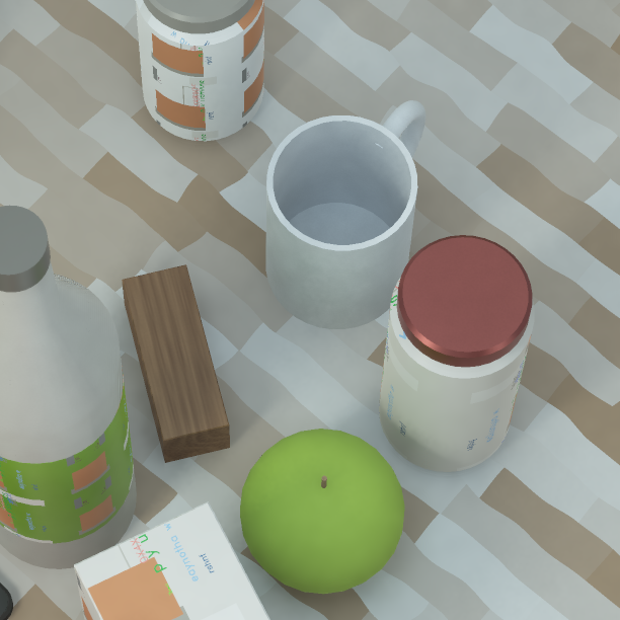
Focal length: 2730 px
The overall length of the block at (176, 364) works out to 9 cm.
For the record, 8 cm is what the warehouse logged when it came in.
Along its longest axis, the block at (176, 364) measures 8 cm.
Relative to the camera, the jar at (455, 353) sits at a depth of 104 cm.
